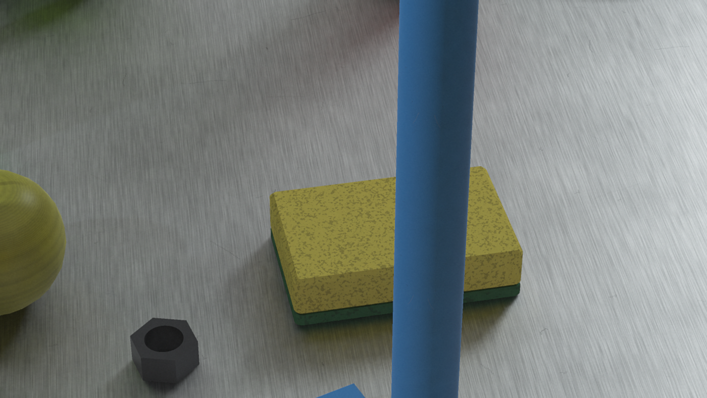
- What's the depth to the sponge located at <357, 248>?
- 81.1cm
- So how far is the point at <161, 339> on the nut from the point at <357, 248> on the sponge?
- 9.5cm
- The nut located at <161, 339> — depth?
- 79.4cm
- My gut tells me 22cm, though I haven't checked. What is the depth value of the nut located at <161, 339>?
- 79.4cm
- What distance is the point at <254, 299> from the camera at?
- 82.3cm
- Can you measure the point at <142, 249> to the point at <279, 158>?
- 9.4cm
